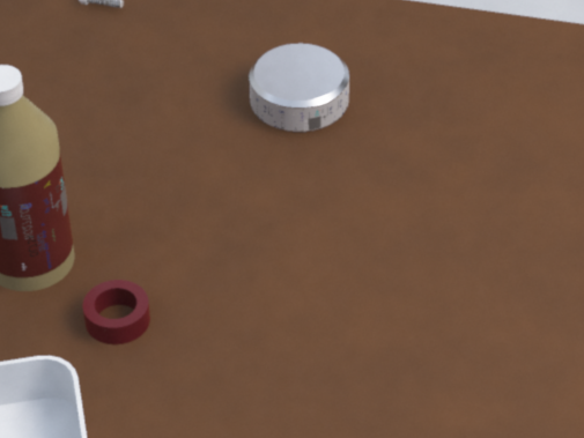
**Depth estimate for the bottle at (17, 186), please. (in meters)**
1.24 metres.

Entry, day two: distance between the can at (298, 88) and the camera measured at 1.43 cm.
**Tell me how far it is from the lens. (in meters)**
That 1.43 cm doesn't fit this picture. I'd estimate 1.43 metres.

